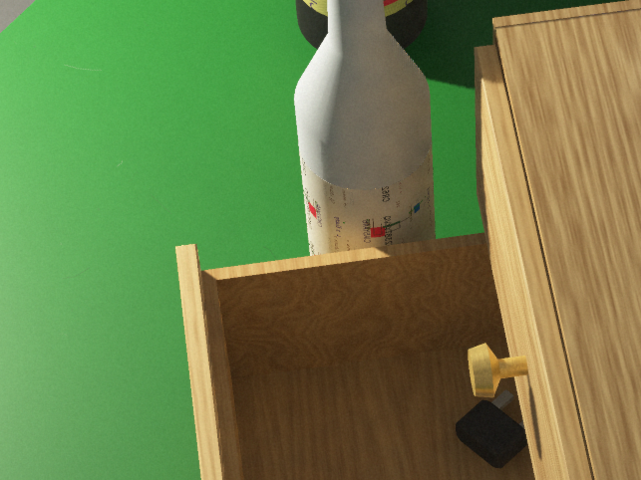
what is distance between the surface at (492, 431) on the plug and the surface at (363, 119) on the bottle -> 0.2 m
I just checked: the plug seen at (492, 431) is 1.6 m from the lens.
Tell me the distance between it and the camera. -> 1.6 m
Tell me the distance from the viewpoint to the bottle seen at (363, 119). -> 1.5 m
